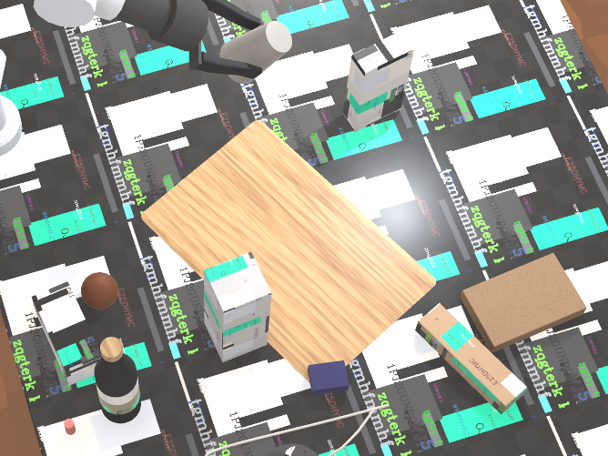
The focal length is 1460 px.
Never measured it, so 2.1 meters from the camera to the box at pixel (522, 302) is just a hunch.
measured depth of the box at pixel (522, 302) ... 2.2 meters
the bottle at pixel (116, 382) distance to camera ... 2.03 meters
